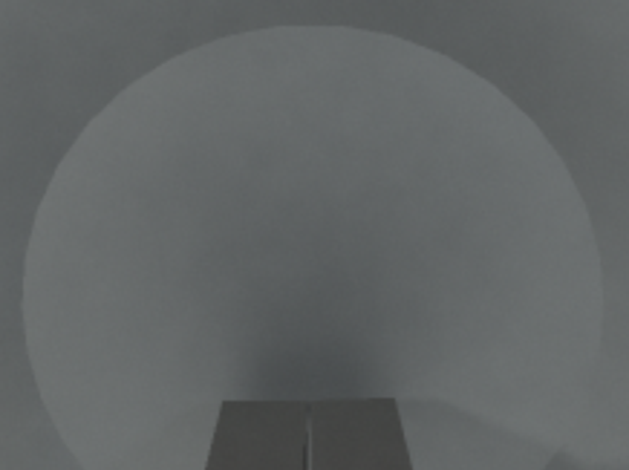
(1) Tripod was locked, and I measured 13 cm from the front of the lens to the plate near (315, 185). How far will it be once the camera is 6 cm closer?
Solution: Going by the figure you gave, it's 7 cm.
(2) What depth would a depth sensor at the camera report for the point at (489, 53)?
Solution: It's 12.2 cm away.
